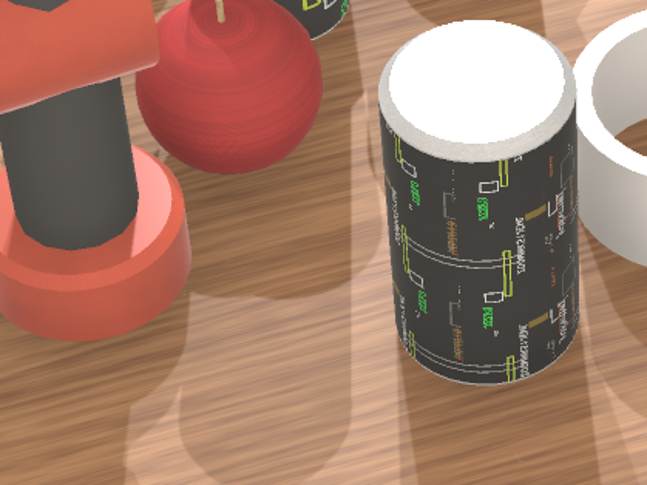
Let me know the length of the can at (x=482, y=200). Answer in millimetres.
132 mm
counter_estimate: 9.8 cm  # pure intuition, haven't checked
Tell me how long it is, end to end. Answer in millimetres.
132 mm
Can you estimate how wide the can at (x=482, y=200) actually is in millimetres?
64 mm
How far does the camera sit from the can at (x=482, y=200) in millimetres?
1081 mm
